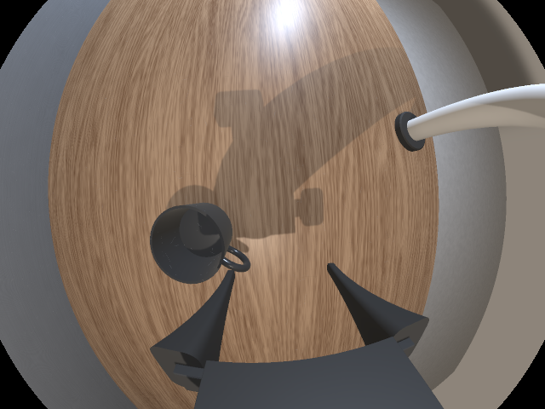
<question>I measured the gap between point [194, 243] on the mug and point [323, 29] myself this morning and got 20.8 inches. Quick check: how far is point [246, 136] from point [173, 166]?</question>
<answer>Straight line: 5.1 inches.</answer>
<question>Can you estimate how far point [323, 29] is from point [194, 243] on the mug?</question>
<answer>Using the given value, 20.8 inches.</answer>
